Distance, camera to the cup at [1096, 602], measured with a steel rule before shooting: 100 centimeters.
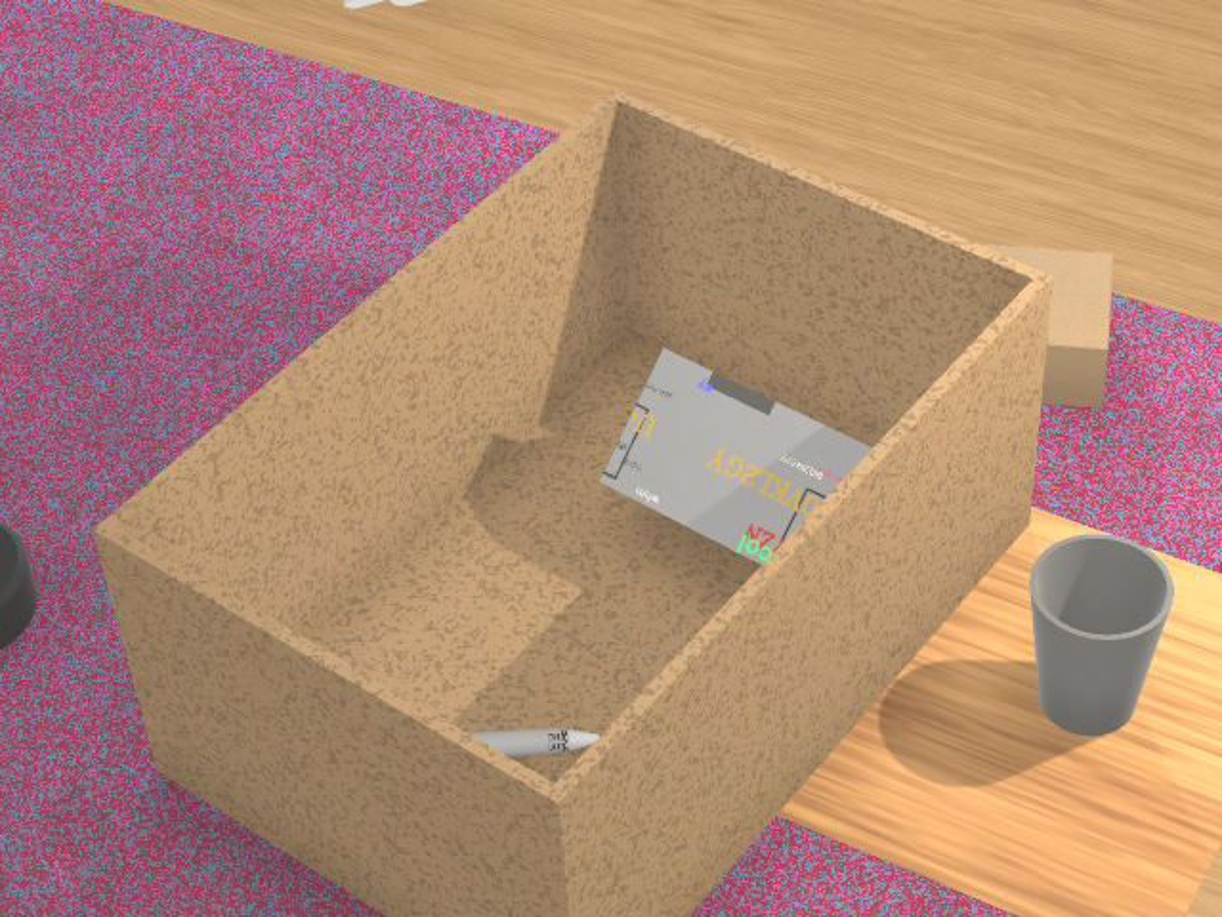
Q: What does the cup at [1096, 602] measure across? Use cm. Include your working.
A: Depth ≈ 100.0 cm (your figure)
Endpoints: (1033, 634), (1159, 634)
Span in pixels = 1159 − 1033 = 126 px
Focal length ≈ 2660 px
Actual span = depth × span in pixels / focal length = 100.0 × 126 / 2660 = 4.7 cm
